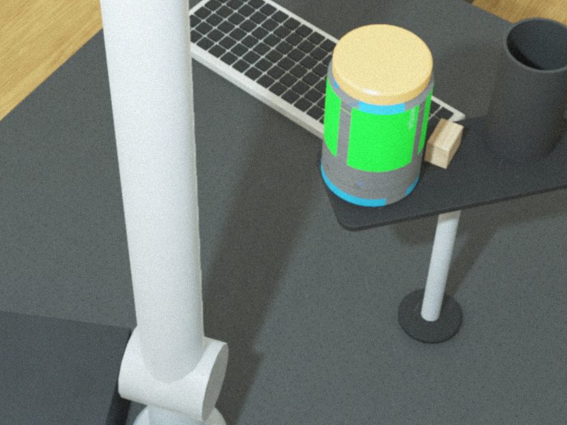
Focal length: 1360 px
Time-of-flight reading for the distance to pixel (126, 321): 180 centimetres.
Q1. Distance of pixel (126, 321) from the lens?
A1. The camera is 180 centimetres from pixel (126, 321).

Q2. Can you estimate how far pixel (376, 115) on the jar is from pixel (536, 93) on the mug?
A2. Straight line: 19.9 centimetres.

